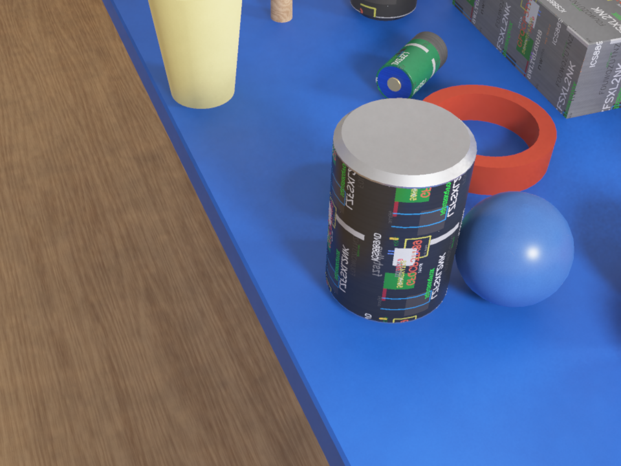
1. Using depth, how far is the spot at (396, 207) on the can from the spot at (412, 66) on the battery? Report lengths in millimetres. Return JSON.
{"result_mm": 243}
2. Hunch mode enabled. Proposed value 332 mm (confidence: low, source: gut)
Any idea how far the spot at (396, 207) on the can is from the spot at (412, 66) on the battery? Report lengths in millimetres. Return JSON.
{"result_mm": 243}
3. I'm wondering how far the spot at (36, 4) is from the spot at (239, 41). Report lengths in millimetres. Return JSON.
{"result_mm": 1632}
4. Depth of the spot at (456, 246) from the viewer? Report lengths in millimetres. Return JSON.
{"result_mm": 441}
